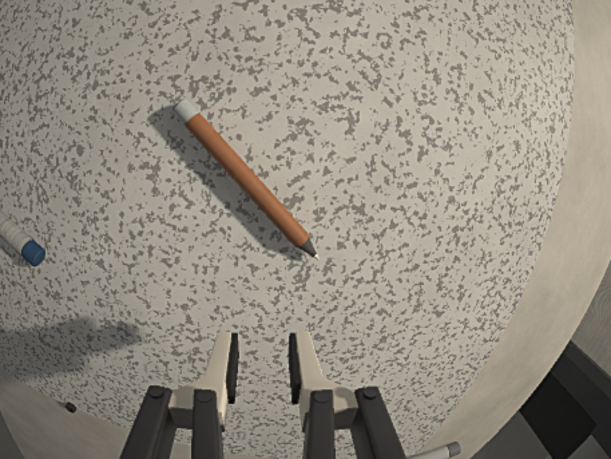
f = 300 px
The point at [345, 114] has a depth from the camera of 135mm.
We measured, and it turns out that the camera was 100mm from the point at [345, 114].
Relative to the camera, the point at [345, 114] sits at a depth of 100mm.
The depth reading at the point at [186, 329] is 120mm.
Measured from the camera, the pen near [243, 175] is 96mm away.
